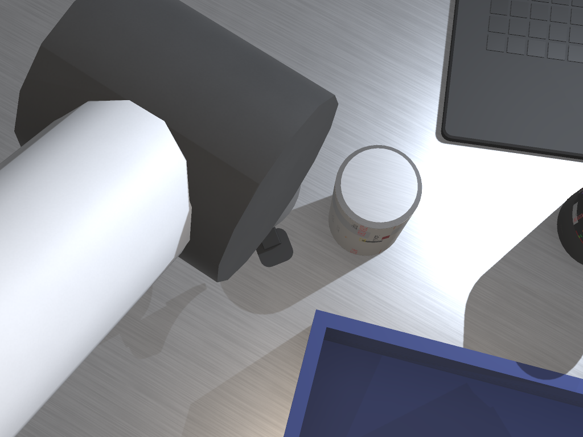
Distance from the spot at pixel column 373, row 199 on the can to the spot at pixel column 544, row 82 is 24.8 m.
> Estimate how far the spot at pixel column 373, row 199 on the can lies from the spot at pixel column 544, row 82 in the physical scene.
That 24.8 m doesn't fit this picture. I'd estimate 24.8 cm.
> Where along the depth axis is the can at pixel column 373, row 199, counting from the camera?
58.3 cm
